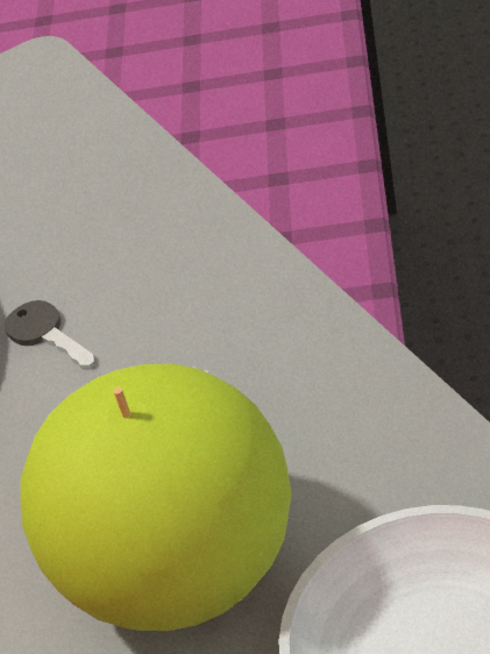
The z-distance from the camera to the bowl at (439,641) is 15.7 inches.
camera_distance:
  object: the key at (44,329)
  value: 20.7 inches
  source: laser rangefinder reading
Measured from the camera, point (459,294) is 72.4 inches away.
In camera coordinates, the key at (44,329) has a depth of 20.7 inches.
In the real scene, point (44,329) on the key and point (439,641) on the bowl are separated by 8 inches, point to point.
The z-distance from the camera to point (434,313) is 71.7 inches.
